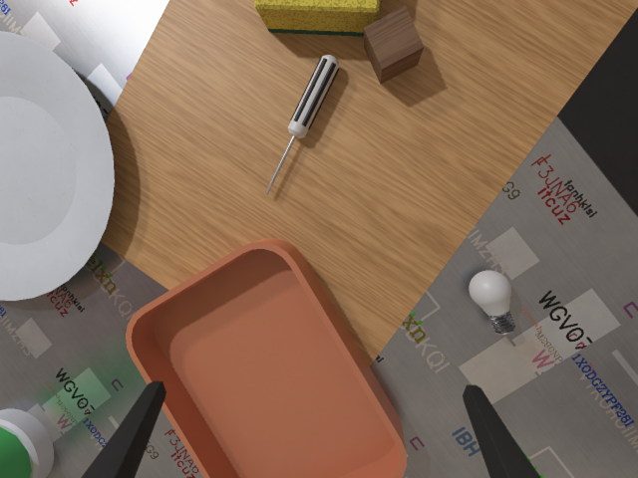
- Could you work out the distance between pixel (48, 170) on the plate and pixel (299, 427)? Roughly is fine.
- 14in
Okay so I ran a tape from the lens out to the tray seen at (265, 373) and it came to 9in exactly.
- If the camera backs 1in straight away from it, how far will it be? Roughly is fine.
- It works out to 10in.
